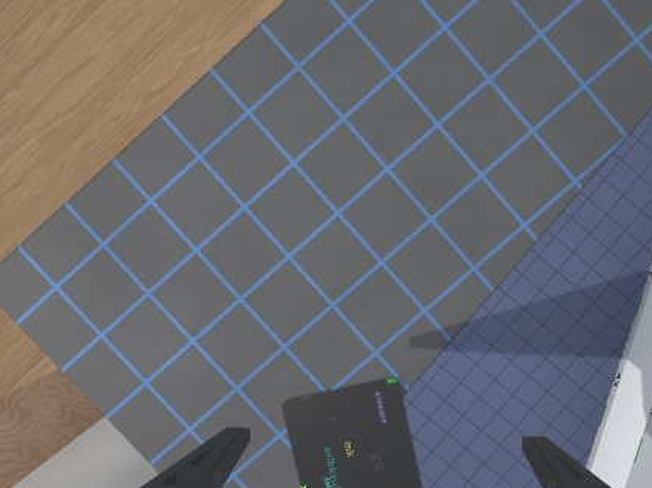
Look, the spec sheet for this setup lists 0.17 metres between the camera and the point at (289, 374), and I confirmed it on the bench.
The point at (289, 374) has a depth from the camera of 0.17 metres.
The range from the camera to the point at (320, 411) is 0.17 metres.
